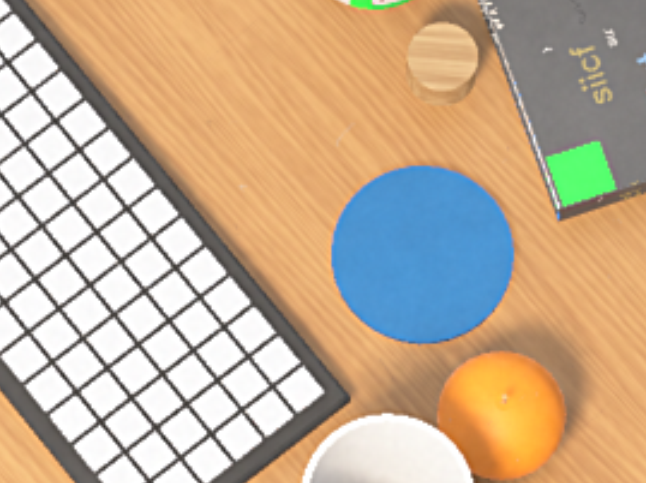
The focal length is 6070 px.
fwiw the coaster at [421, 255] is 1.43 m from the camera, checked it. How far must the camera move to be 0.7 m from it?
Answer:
0.73 m
